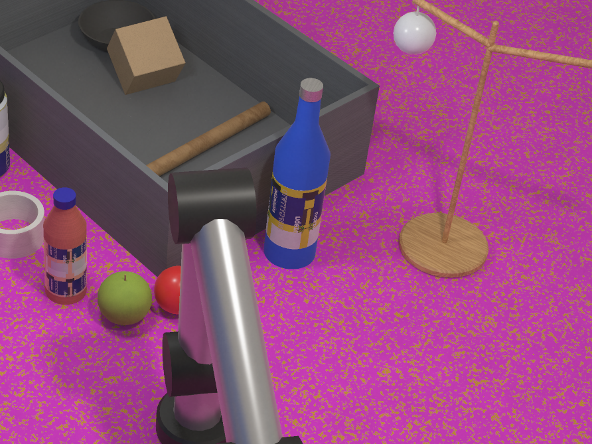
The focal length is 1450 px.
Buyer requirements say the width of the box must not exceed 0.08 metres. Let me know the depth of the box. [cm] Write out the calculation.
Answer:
Physical span ≈ 10.9 cm
Endpoints: (113, 64), (177, 46)
Span in pixels = sqrt((177 - 113)^2 + (64 - 46)^2) = 66 px
Depth = focal length * physical span / span in pixels = 1450 * 10.9 / 66 = 239.5 cm
